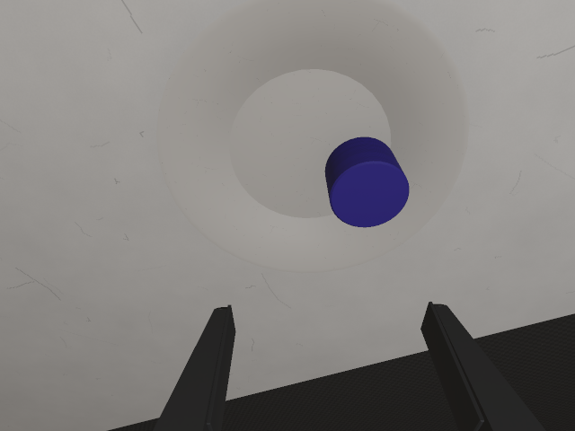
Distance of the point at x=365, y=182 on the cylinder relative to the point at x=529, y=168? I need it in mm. 117 millimeters
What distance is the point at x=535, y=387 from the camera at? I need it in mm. 1977 millimeters
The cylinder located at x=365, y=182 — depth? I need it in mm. 177 millimeters
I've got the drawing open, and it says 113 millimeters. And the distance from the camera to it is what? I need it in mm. 113 millimeters
